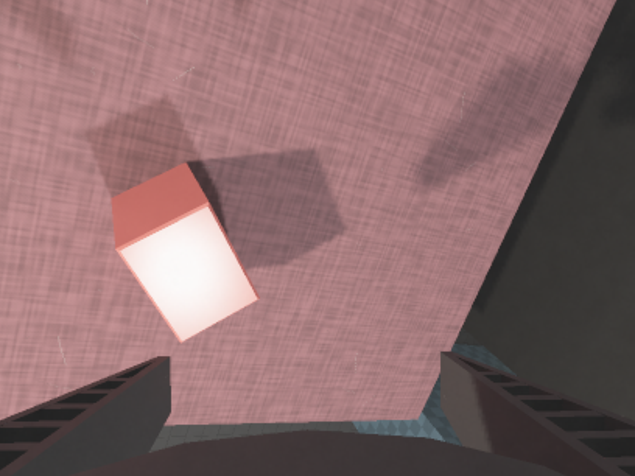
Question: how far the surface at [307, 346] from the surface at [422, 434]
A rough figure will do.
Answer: about 107 centimeters

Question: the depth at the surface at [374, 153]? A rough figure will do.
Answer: about 32 centimeters

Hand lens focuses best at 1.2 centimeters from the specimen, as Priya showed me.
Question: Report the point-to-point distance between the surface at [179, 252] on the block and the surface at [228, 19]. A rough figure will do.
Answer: about 13 centimeters

